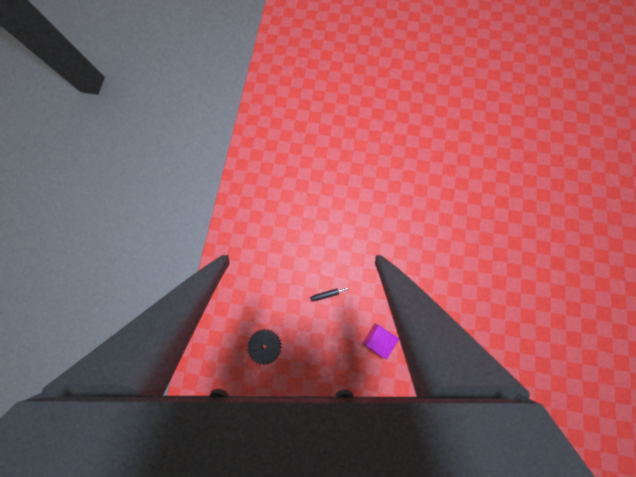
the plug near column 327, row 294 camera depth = 38.3 cm.
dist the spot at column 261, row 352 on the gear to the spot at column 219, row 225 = 19.1 cm.
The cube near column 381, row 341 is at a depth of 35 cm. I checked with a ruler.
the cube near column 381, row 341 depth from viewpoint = 35 cm.
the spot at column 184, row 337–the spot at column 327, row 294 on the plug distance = 28.3 cm.
